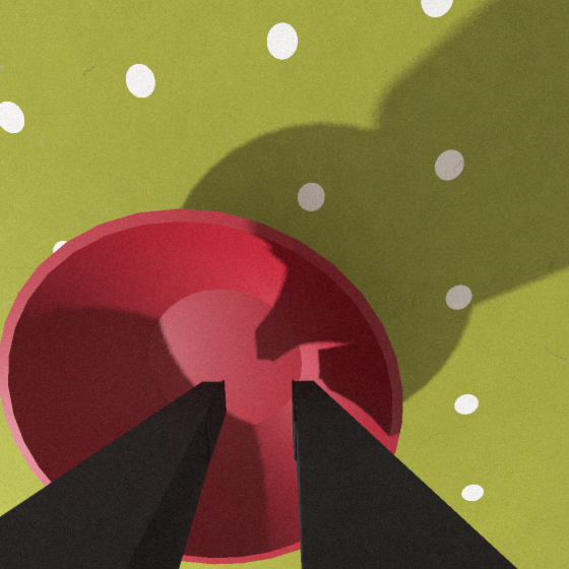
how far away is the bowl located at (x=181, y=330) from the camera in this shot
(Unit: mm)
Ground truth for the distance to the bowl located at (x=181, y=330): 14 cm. The depth is 140 mm.
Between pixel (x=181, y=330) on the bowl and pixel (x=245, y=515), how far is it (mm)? 100 mm
